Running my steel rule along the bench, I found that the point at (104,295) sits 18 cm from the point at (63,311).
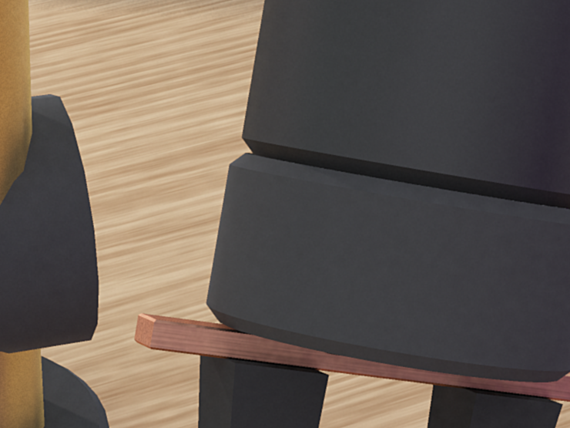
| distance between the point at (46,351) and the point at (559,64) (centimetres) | 56 |
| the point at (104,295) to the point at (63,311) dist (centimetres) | 18 |
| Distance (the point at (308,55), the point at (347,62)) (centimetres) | 0.8 |
